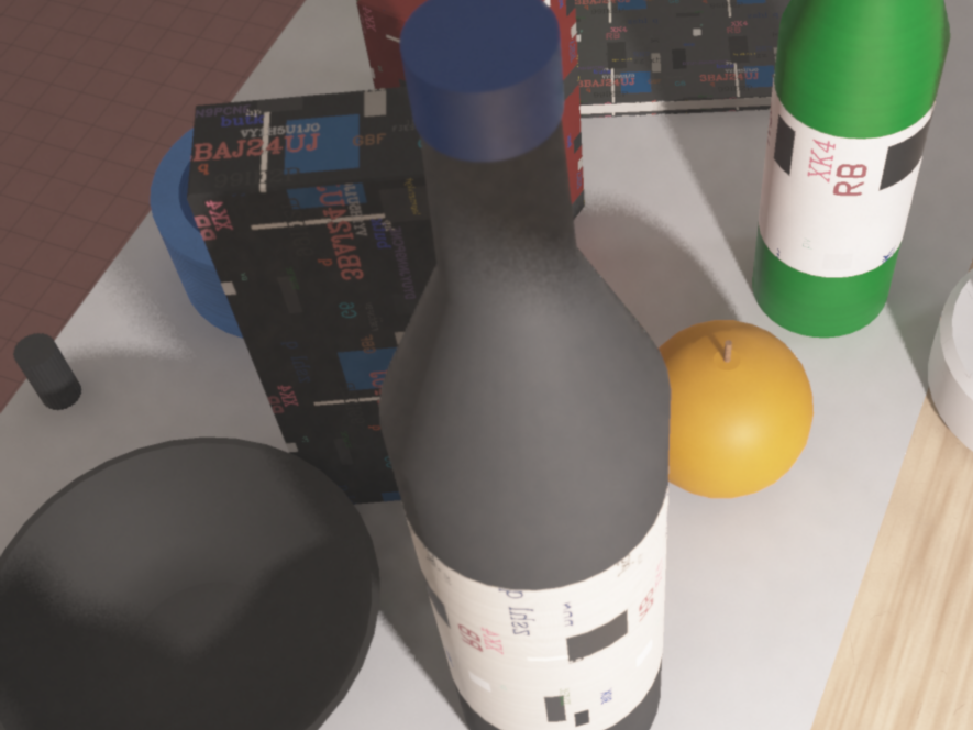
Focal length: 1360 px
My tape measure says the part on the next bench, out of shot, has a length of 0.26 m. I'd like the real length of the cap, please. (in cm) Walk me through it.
Distance from the camera: about 57.9 cm
Edge pixels: (26, 337), (69, 407)
Size in the image = sqrt((69 - 26)^2 + (407 - 337)^2) = 82 px
True size = distance from the camera * size in the image / focal length = 57.9 * 82 / 1360 = 3.5 cm
